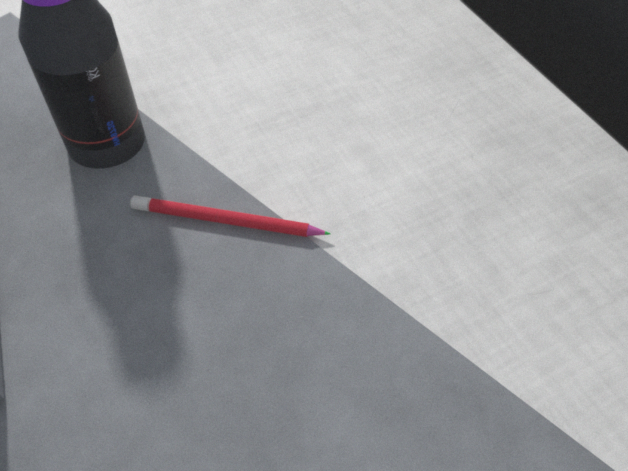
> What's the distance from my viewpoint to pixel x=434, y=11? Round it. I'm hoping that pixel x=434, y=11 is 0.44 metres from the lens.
Pixel x=434, y=11 sits about 0.47 metres away.
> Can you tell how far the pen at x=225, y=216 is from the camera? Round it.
Maybe 0.35 metres.
